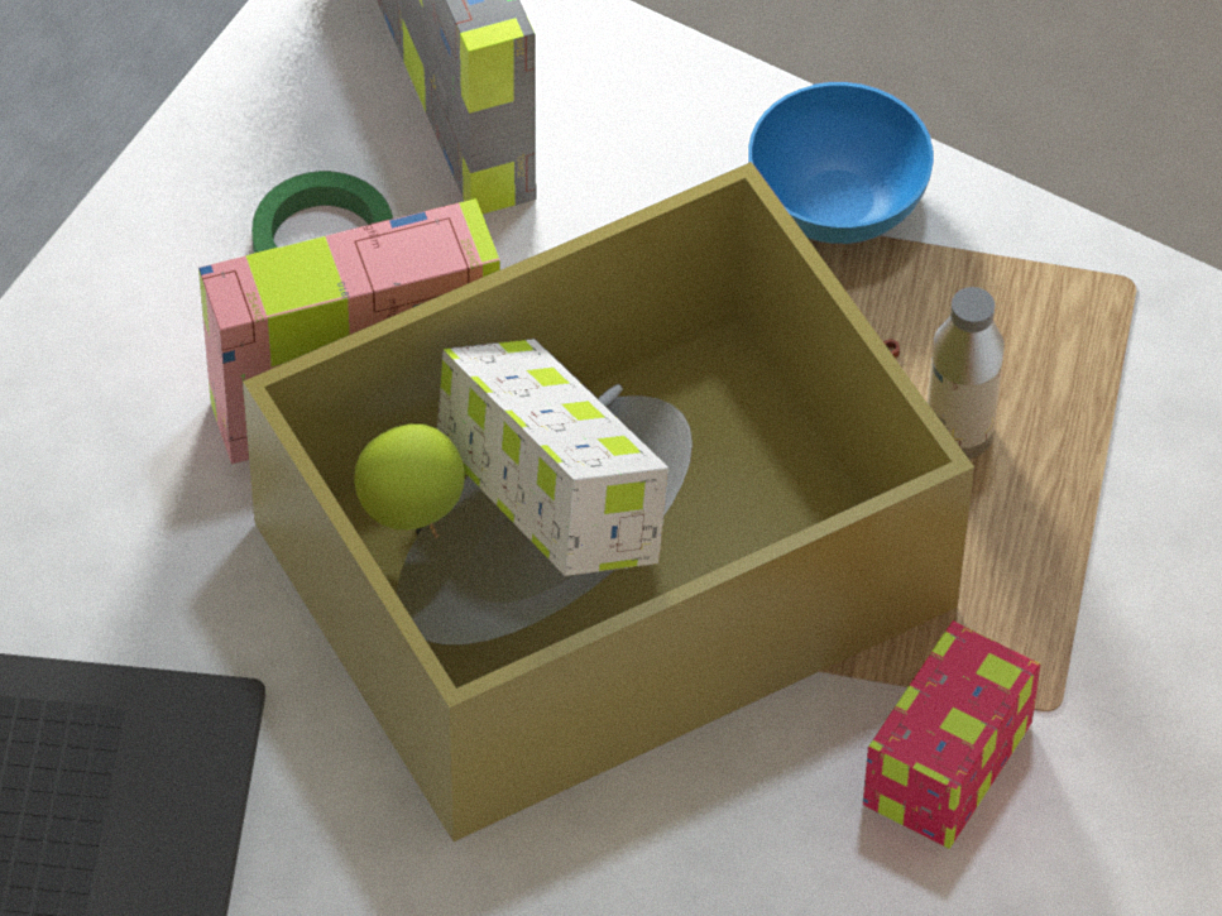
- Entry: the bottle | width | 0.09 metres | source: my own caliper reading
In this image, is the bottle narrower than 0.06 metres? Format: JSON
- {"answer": false}
